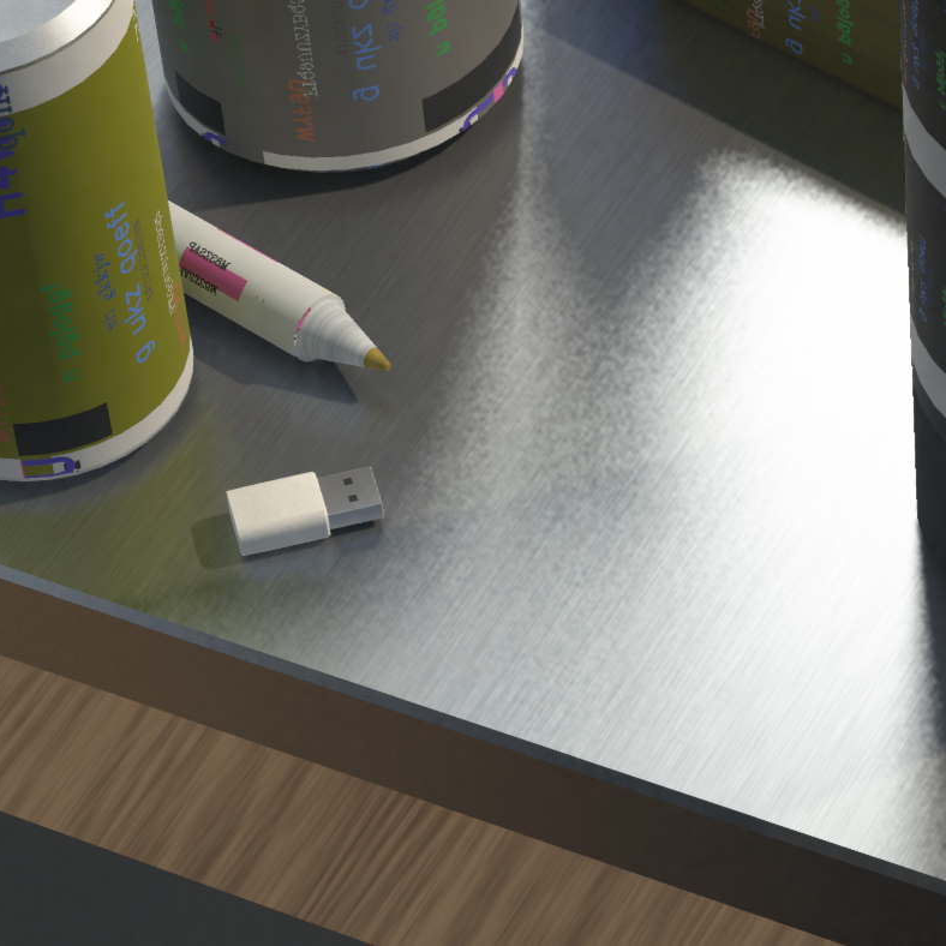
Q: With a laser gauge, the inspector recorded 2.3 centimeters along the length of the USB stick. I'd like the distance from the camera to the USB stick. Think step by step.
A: Physical size ≈ 2.3 cm, as given
Endpoints: (233, 523), (378, 491)
Apparent size = sqrt((378 - 233)^2 + (523 - 491)^2) = 148 px
Focal length ≈ 5120 px
Depth = focal length * physical size / apparent size = 5120 * 2.3 / 148 = 79.6 cm
